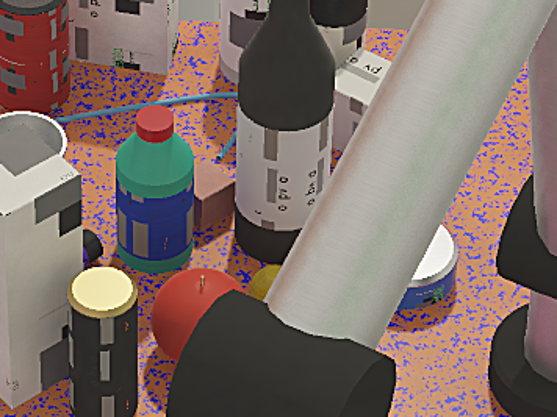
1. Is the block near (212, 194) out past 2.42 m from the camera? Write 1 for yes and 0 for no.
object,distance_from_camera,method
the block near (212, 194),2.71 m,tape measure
1
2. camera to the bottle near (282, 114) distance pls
2.58 m
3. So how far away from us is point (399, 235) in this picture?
1.95 m
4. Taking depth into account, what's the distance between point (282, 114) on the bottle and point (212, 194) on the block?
0.16 m
